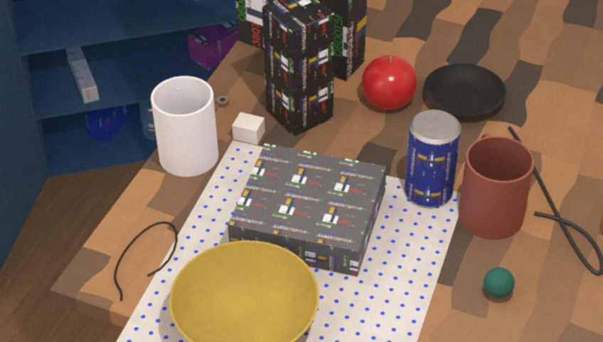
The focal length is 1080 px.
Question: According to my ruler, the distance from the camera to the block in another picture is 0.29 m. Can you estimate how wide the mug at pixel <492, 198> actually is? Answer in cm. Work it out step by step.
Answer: Distance: about 136.3 cm
Edge pixels: (462, 181), (527, 194)
Apparent span = sqrt((527 - 462)^2 + (194 - 181)^2) = 66 px
Real span = distance * apparent span / focal length = 136.3 * 66 / 1080 = 8.3 cm
